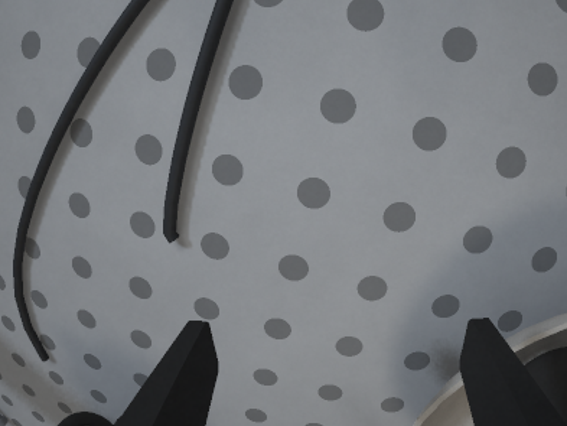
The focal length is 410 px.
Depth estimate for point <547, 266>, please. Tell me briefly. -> The camera sees point <547, 266> at a depth of 0.157 metres.
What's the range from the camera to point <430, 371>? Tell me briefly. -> The camera sees point <430, 371> at a depth of 0.19 metres.
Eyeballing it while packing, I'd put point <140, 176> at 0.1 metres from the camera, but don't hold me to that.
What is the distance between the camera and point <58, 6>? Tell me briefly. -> In camera coordinates, point <58, 6> has a depth of 0.147 metres.
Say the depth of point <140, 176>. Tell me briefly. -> The camera sees point <140, 176> at a depth of 0.172 metres.
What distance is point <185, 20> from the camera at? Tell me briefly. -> Relative to the camera, point <185, 20> sits at a depth of 0.143 metres.
